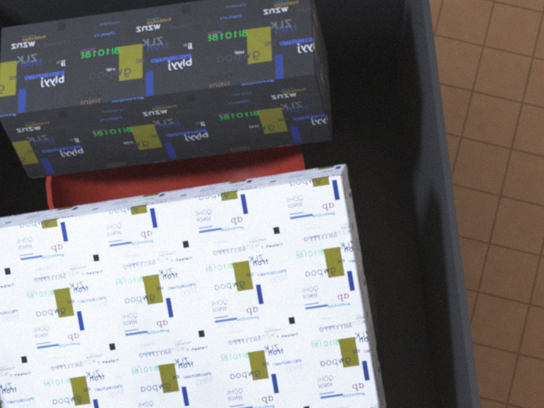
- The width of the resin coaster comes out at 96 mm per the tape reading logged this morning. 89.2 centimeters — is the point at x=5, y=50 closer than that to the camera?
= No.
